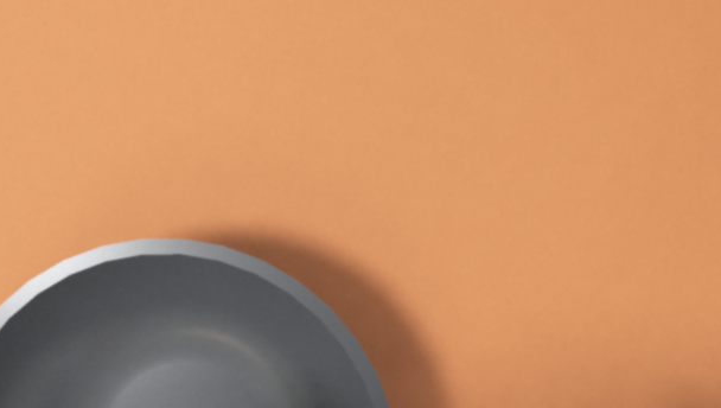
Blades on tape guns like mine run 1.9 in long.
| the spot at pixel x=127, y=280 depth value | 7 in |
